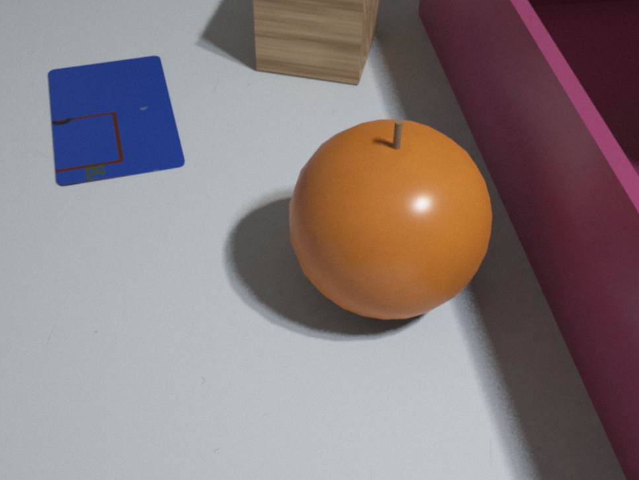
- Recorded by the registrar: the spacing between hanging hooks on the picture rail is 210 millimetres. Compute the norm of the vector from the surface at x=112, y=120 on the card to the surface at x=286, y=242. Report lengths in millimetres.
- 110 millimetres
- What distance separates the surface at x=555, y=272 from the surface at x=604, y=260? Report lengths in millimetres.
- 40 millimetres
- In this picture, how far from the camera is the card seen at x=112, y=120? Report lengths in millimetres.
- 381 millimetres
